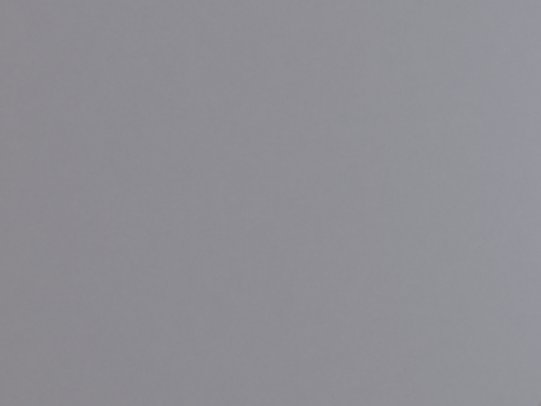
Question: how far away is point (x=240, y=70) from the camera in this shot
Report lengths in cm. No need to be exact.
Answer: The camera is separated from point (x=240, y=70) by 67cm.

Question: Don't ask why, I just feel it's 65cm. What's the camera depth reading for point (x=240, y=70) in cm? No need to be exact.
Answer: The distance between the lens and point (x=240, y=70) is 67cm.

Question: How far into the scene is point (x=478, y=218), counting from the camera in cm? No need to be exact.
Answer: The distance from the camera to point (x=478, y=218) is 66cm.

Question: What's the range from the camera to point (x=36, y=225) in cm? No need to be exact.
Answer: Relative to the camera, point (x=36, y=225) sits at a depth of 66cm.

